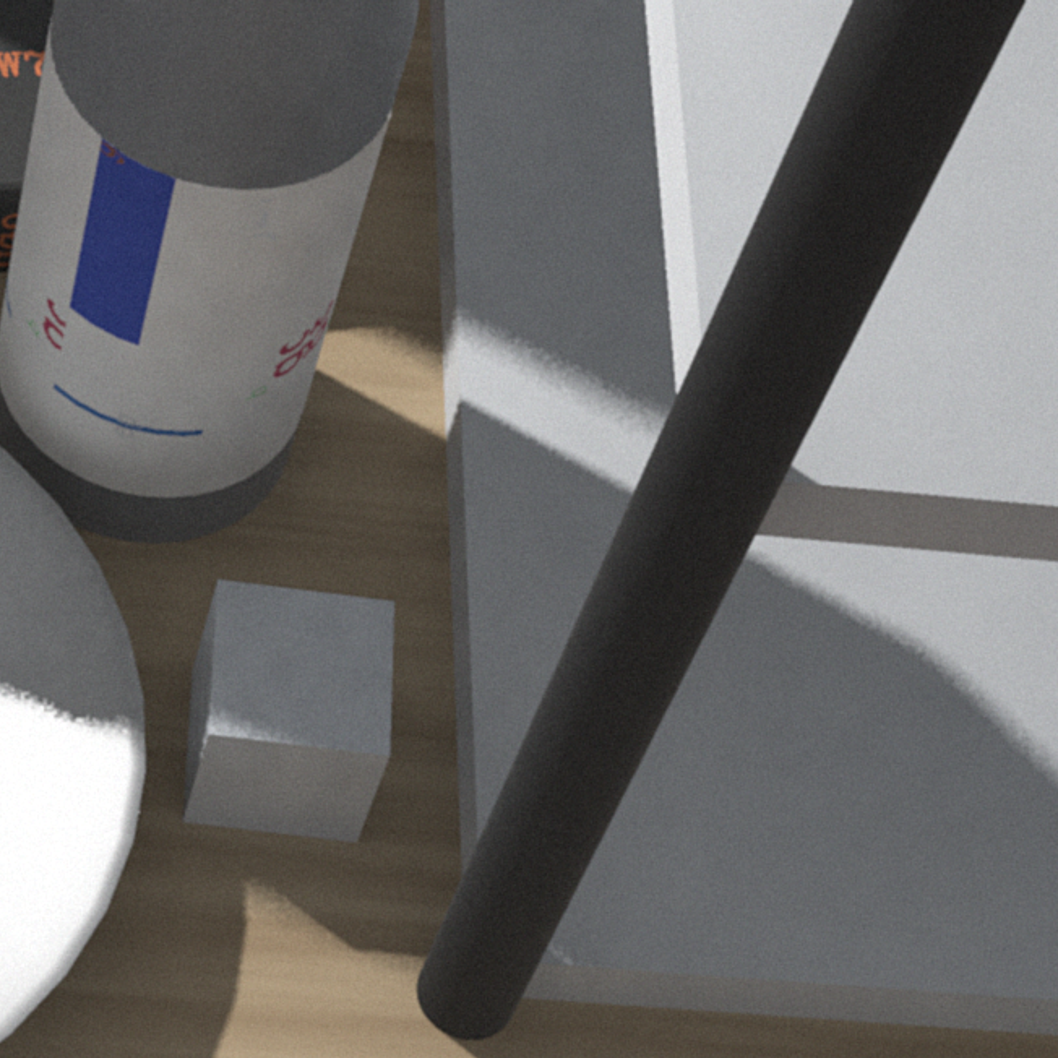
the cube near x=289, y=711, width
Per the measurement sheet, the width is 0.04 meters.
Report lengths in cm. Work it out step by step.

Physical size = 4.0 cm (from the question)
So the width is 4.0 cm.
